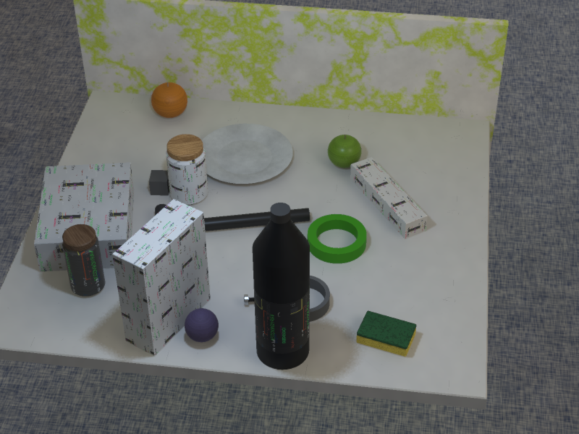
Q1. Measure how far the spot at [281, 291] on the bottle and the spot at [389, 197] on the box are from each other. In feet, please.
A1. approx 1.5 feet

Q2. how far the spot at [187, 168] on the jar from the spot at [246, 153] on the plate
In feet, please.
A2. That's roughly 0.7 feet.

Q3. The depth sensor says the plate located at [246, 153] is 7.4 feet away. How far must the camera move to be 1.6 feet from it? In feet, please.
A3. It works out to 5.8 feet.

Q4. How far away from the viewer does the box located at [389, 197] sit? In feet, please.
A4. 6.9 feet from the camera.

